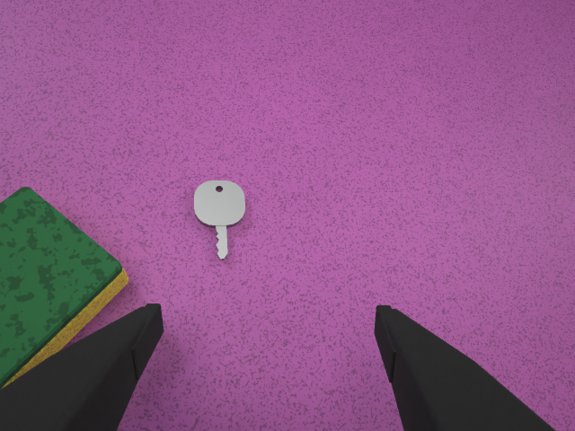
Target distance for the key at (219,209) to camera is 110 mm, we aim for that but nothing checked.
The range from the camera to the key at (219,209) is 217 mm.
